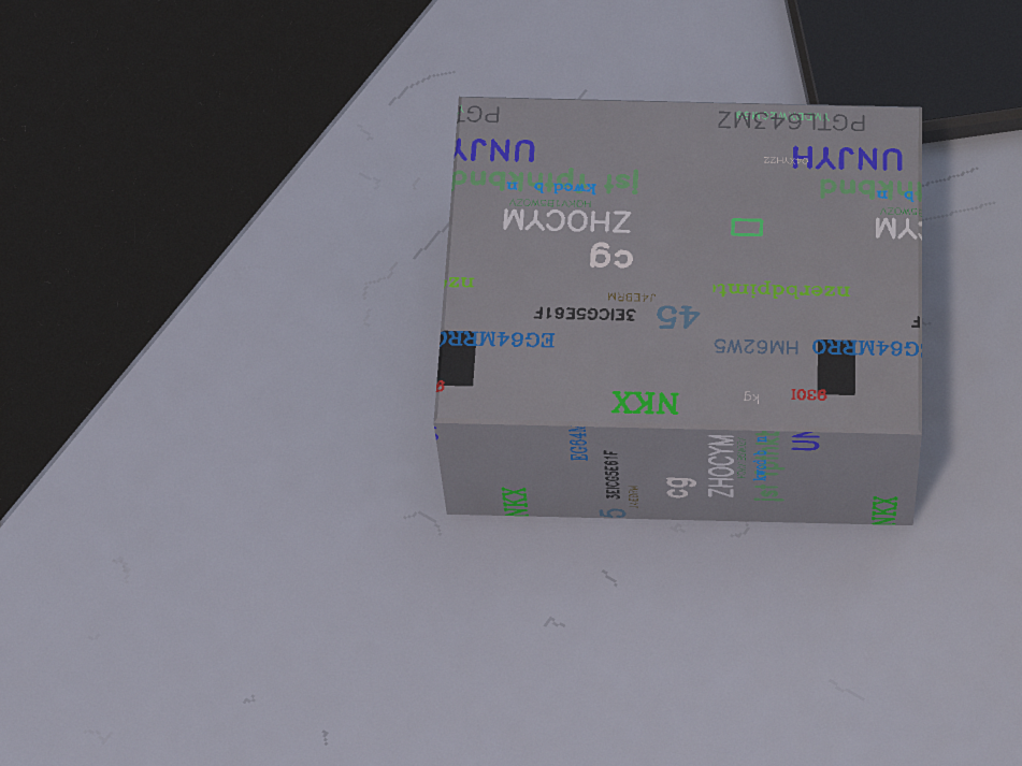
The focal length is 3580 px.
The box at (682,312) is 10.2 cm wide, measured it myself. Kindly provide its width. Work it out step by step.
Physical size = 10.2 cm (as stated)
No estimate is needed, so the answer is 10.2 cm.
